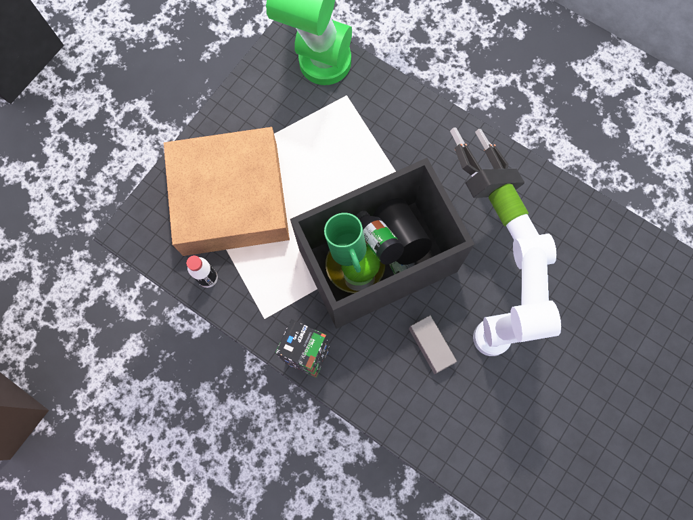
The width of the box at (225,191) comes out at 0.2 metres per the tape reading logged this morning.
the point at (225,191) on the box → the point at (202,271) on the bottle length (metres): 0.15
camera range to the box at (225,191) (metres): 1.16
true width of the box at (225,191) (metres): 0.2
